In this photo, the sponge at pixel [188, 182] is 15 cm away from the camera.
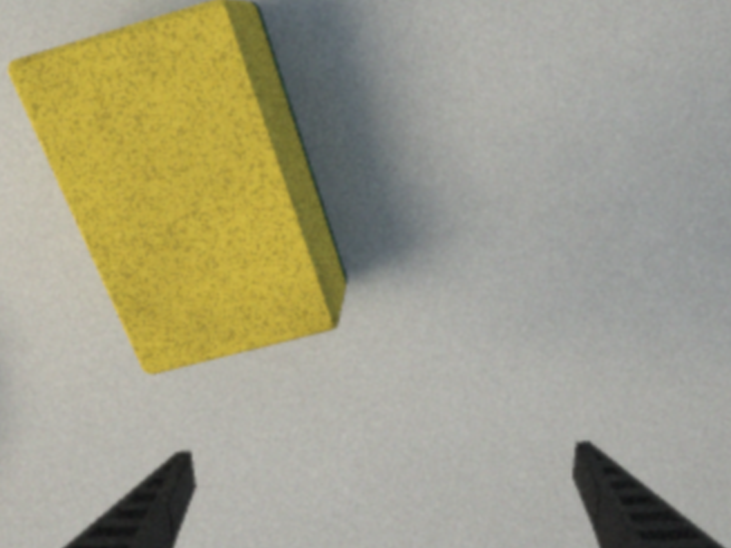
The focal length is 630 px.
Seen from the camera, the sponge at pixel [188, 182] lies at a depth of 15 cm.
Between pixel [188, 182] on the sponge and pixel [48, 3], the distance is 7 cm.
